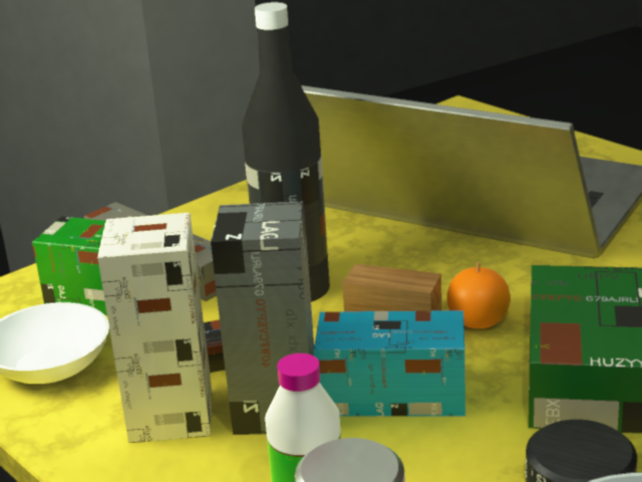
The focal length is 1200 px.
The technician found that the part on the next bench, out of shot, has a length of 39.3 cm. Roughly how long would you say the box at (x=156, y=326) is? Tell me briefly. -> I'd put the box at (x=156, y=326) at 19.3 cm.
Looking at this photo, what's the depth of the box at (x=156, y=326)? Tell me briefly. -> The camera is 98 cm from the box at (x=156, y=326).
